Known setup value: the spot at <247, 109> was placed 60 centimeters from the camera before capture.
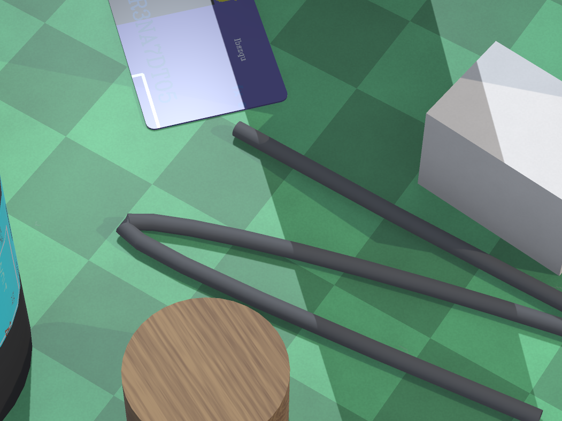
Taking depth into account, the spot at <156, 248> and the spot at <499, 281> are 10.2 centimeters apart.
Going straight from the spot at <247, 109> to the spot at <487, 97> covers 8.3 centimeters.
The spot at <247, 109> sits 60 centimeters from the camera.
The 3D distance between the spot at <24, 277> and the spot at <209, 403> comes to 8.5 centimeters.
